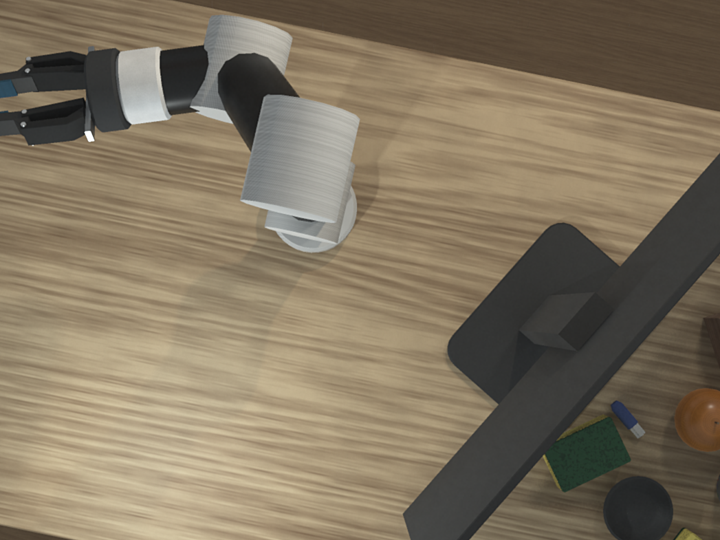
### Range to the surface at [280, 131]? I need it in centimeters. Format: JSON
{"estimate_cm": 98.1}

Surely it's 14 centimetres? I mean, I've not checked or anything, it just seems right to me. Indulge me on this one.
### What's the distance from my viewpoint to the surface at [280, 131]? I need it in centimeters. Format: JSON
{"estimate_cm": 98.1}

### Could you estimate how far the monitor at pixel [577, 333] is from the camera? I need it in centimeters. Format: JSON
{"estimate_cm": 123.6}

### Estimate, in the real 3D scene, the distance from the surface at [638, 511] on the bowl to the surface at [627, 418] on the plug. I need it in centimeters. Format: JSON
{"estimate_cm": 11.2}

